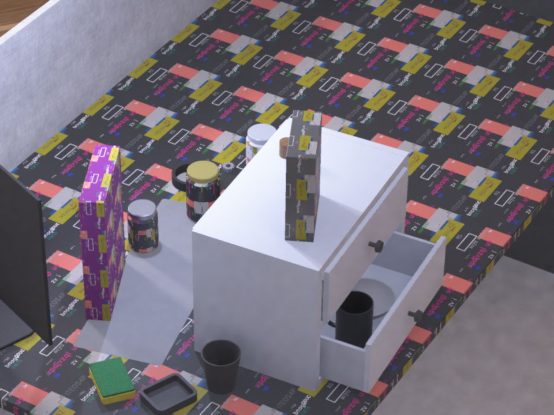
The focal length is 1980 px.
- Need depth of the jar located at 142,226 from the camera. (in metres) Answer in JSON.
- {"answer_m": 4.45}
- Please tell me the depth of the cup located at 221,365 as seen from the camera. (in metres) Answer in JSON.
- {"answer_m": 4.07}
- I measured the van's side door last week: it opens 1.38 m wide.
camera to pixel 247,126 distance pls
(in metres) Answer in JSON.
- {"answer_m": 4.91}
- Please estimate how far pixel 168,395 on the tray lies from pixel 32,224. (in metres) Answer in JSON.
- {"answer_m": 0.51}
